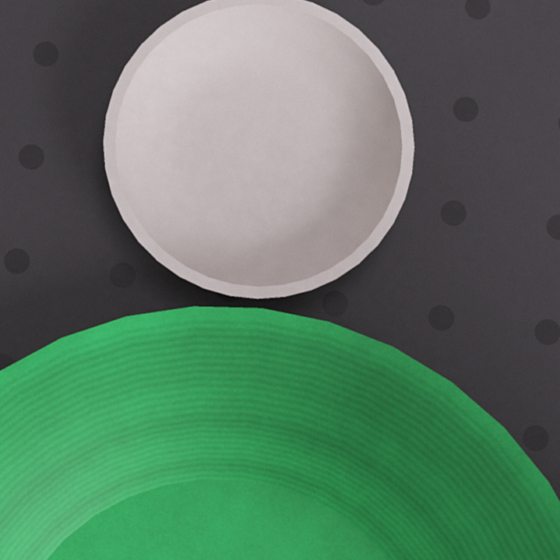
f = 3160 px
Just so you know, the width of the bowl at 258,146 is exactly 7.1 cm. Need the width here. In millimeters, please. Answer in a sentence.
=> The answer is 71mm.
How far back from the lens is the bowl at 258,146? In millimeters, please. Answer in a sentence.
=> That's 738mm.
